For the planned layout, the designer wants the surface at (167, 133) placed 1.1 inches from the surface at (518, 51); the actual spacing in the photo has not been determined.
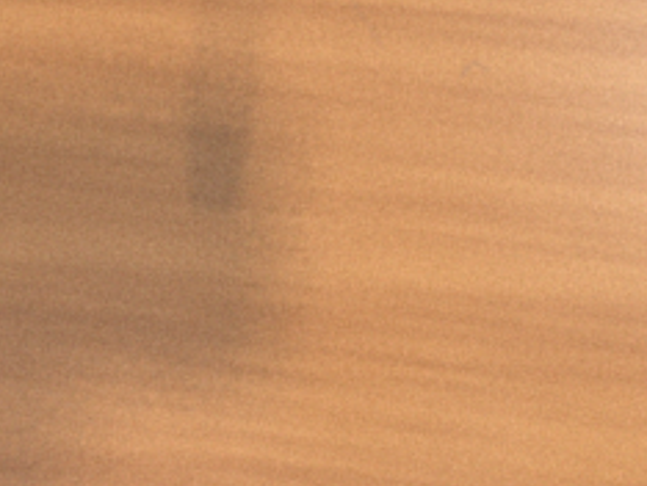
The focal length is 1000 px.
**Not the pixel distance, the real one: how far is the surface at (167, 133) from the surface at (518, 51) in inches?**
Roughly 2.2 inches.

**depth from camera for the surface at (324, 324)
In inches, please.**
The surface at (324, 324) sits about 6.3 inches away.

